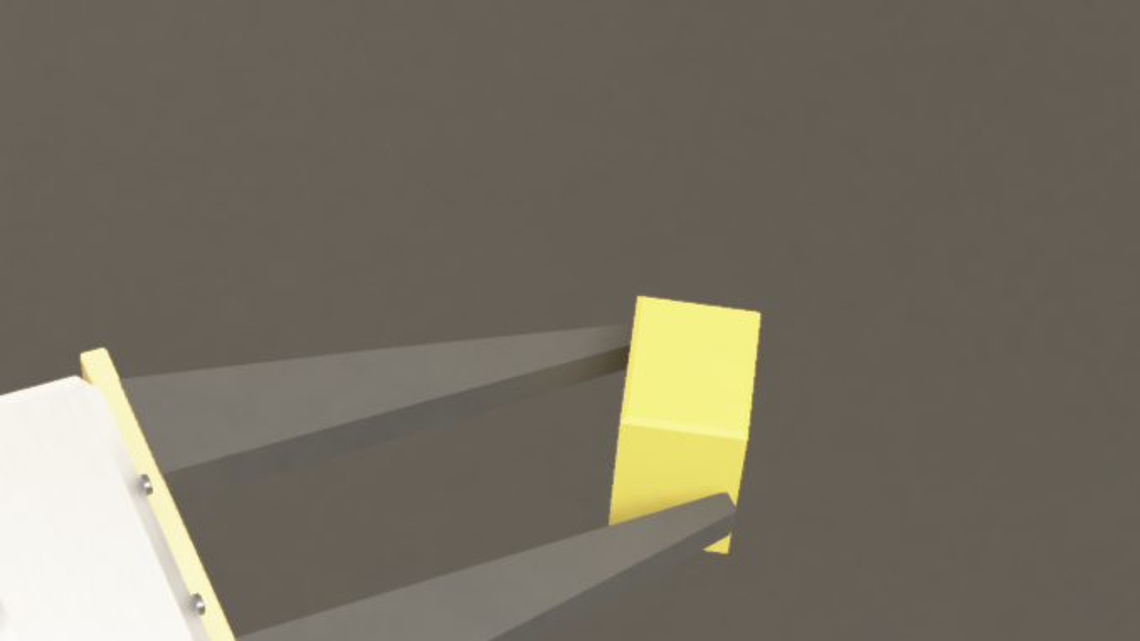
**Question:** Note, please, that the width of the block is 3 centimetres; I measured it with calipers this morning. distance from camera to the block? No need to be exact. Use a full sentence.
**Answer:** Along the camera's viewing axis, the block is 67 centimetres out.

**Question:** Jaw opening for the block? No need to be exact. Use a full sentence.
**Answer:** Width-wise, the block comes in at 3 centimetres.

